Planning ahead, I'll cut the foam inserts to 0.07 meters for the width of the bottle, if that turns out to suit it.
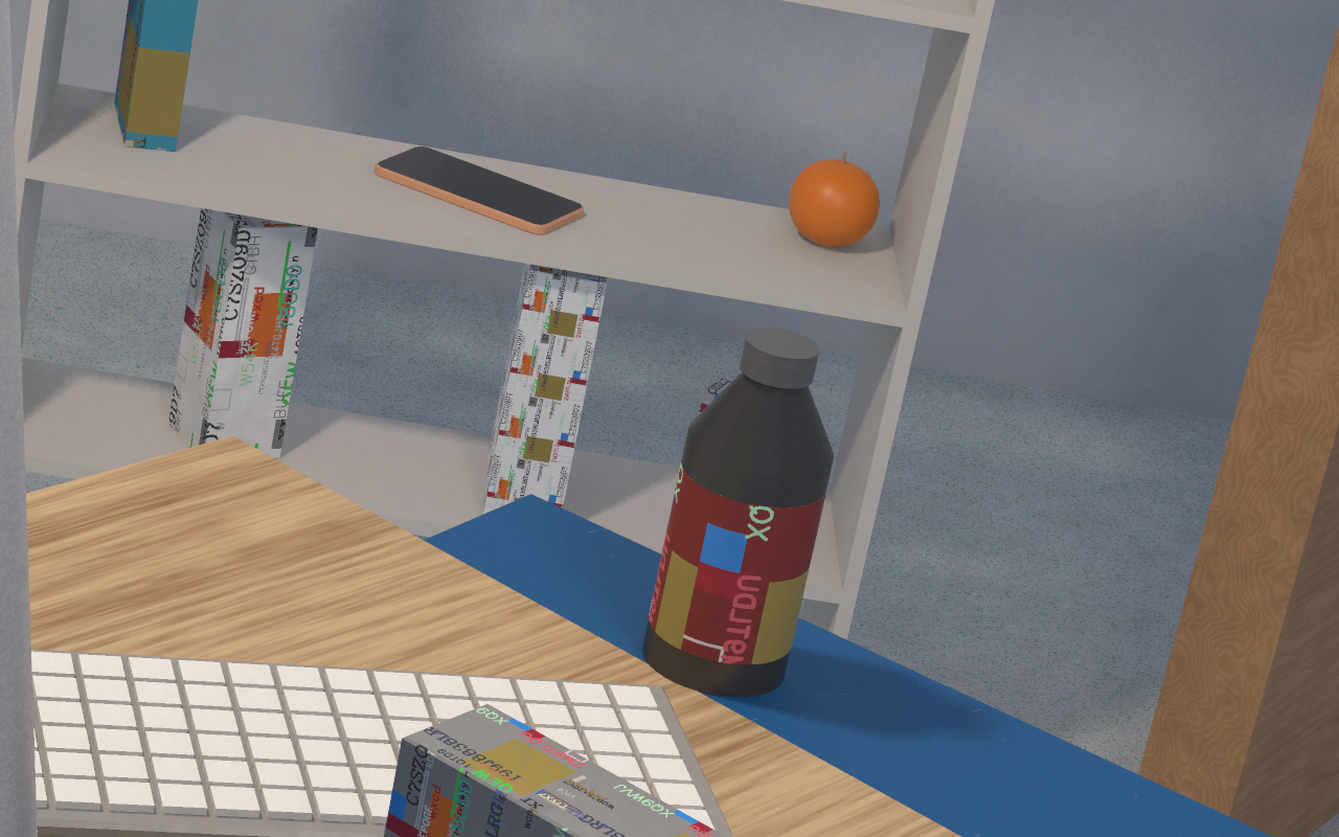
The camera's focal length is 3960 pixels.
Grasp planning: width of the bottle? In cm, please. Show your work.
Distance: about 158.8 cm
Edge pixels: (674, 496), (817, 527)
Span in the image = sqrt((817 - 674)^2 + (527 - 496)^2) = 146 px
True span = distance * span in the image / focal length = 158.8 * 146 / 3960 = 5.9 cm
